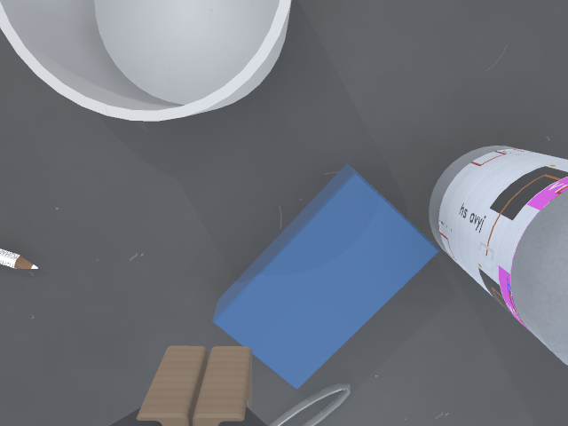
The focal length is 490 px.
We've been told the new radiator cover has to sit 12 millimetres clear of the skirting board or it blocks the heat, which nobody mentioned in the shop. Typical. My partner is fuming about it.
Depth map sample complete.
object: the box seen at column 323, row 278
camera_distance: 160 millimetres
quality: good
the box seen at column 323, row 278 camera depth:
160 millimetres
